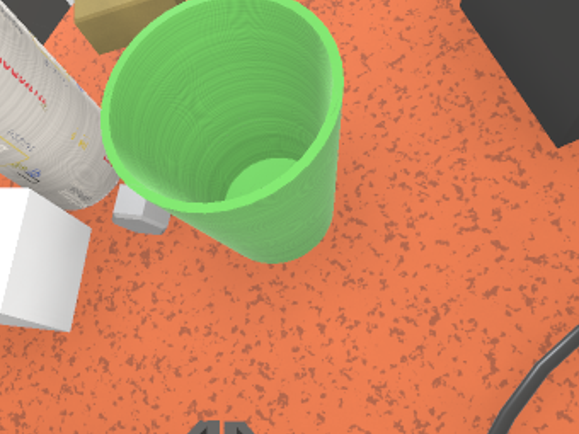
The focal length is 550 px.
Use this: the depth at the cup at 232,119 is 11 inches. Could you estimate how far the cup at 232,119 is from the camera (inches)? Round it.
11 inches
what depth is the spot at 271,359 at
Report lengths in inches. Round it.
11 inches
